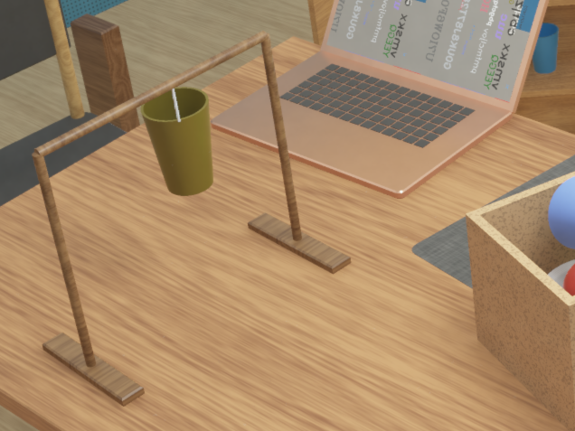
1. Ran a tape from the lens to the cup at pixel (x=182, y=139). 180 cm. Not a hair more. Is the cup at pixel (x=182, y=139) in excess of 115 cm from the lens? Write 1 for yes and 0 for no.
1
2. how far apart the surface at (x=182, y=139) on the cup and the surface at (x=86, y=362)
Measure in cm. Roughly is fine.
26 cm
